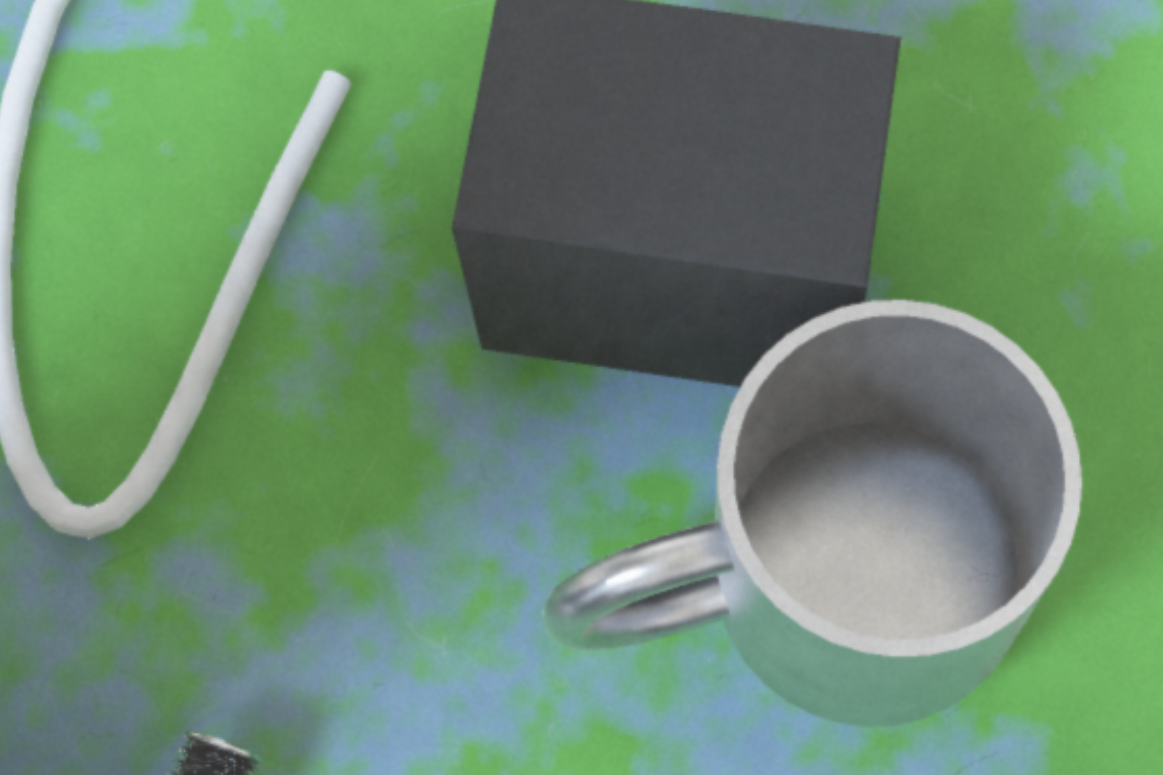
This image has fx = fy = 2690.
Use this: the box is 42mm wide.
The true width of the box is 42mm.
